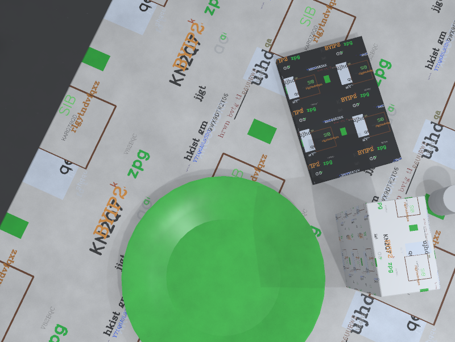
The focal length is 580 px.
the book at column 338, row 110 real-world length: 17.3 centimeters
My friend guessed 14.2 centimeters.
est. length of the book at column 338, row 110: 17.3 centimeters
